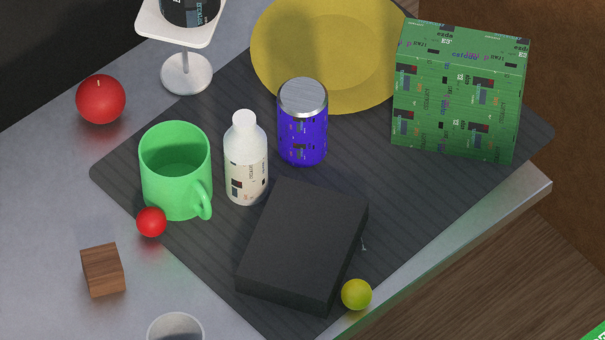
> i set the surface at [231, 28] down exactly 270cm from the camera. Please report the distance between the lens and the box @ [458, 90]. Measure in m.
2.49
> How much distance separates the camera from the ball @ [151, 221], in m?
2.5
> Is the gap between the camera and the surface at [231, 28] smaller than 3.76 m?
Yes
